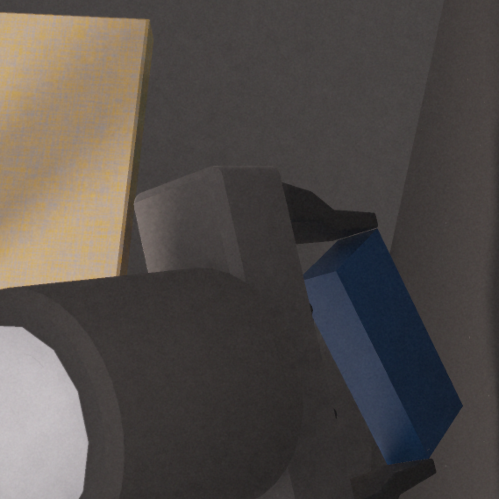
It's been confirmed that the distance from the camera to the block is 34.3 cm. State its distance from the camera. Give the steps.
Depth = 34.3 cm (your figure)
So the depth is 34.3 cm.
